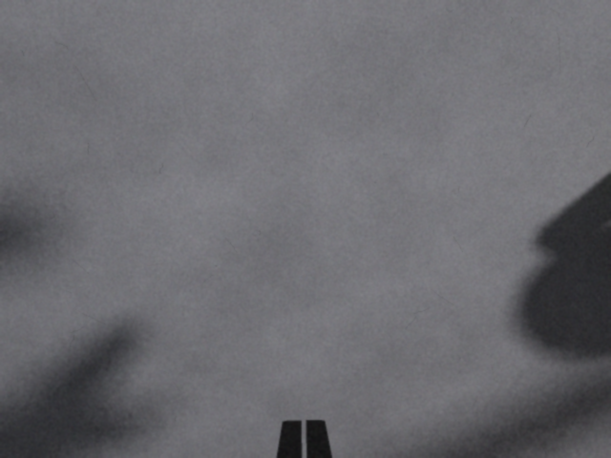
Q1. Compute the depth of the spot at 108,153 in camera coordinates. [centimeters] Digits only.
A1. 22

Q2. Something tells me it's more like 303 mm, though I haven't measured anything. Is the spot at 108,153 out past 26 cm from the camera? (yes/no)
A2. no

